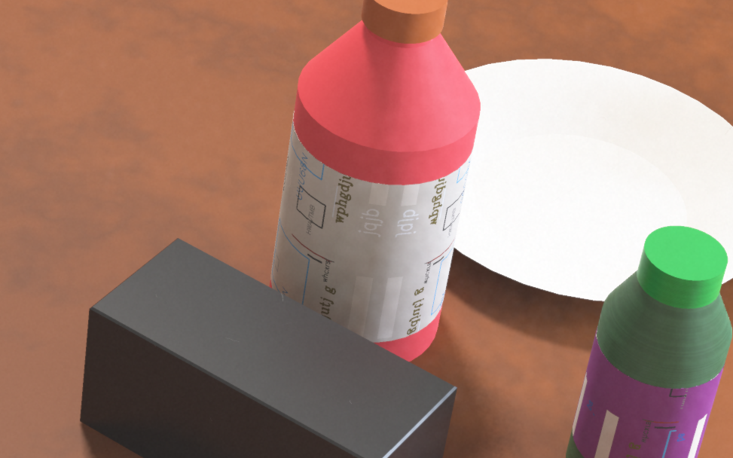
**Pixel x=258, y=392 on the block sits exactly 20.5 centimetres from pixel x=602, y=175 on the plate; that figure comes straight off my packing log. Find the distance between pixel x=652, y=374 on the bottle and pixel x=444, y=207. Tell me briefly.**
Straight line: 8 centimetres.

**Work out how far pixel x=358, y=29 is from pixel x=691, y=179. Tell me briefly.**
Straight line: 17.7 centimetres.

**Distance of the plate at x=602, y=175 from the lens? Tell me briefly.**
It's 84.6 centimetres away.

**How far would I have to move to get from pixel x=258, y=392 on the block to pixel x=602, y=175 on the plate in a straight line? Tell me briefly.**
It comes to 20.5 centimetres.

